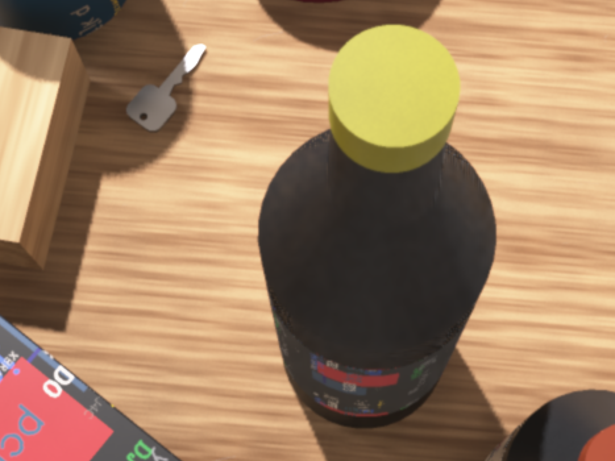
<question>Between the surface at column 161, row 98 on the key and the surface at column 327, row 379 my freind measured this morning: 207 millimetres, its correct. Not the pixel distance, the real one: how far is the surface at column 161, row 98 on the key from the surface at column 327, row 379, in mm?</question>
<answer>207 millimetres.</answer>
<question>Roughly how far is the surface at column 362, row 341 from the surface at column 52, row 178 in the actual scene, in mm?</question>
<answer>About 244 millimetres.</answer>
